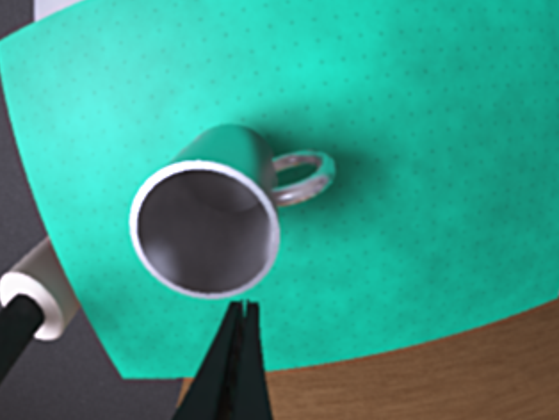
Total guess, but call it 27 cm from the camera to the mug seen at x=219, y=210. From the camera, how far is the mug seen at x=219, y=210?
27.5 cm.
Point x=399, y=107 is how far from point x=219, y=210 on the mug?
16.3 cm.
